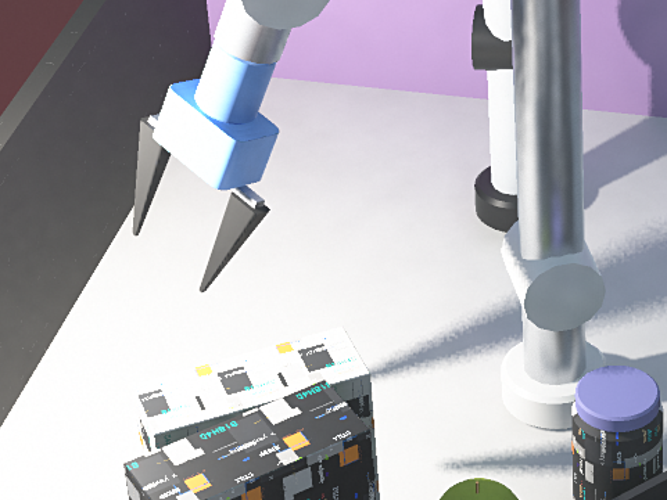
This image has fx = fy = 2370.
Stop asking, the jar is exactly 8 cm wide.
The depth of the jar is 212 cm.
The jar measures 8 cm across.
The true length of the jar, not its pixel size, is 12 cm.
